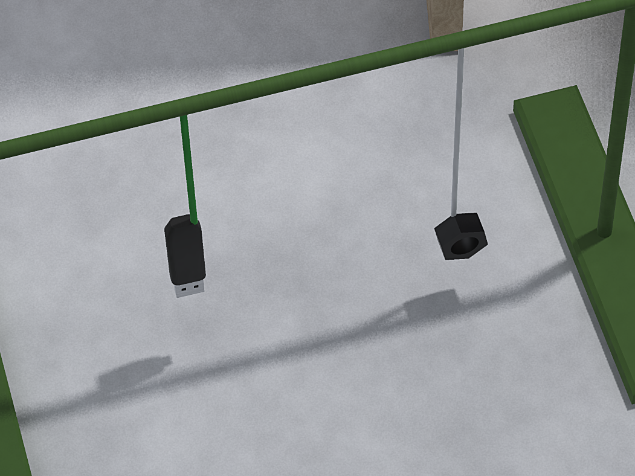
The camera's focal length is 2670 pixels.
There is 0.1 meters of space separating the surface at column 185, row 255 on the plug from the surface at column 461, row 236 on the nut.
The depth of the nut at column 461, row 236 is 0.94 meters.
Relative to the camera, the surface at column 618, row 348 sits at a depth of 0.95 meters.
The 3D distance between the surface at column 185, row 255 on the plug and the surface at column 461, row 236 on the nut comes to 0.1 meters.
